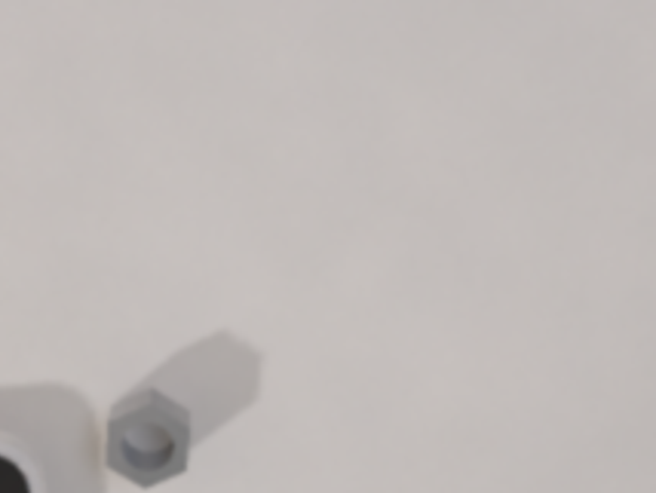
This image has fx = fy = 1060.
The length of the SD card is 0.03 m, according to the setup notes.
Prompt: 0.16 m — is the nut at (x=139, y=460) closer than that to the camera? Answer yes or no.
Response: No

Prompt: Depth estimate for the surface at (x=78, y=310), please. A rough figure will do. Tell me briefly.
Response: In camera coordinates, the surface at (x=78, y=310) has a depth of 0.2 m.

